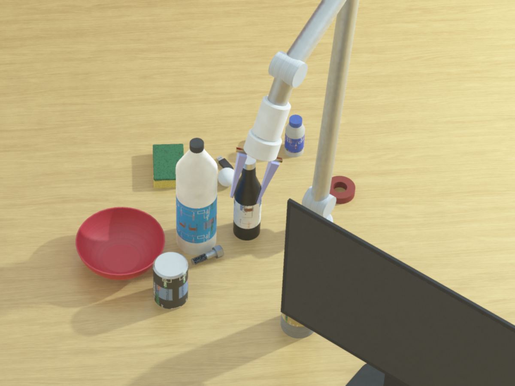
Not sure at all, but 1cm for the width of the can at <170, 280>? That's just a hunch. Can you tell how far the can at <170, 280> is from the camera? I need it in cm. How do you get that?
Physical size ≈ 7.3 cm
Opposite edges: (153, 280), (188, 280)
Size in the image = 188 - 153 = 35 px
Focal length ≈ 1820 px
Distance = focal length * physical size / size in the image = 1820 * 7.3 / 35 = 379.6 cm
